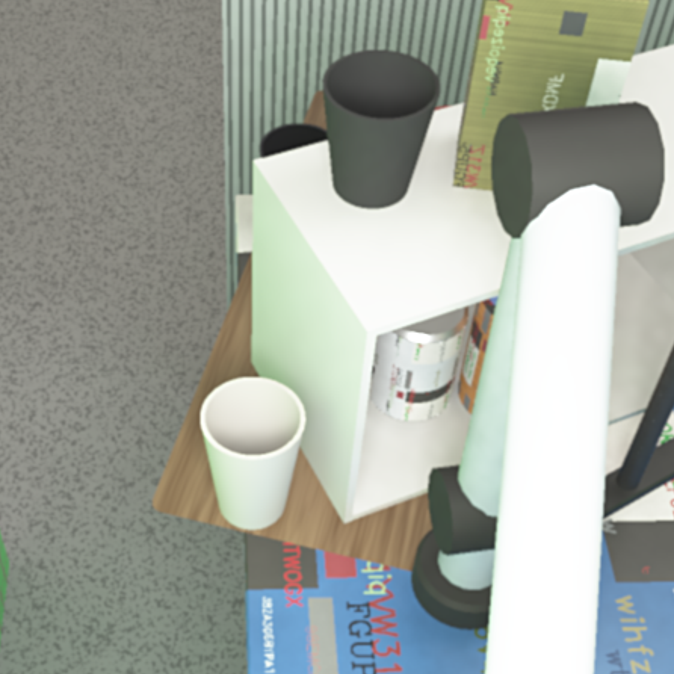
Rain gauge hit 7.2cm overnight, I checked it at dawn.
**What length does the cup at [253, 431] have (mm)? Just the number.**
123

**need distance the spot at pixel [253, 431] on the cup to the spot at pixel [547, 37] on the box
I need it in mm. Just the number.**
371

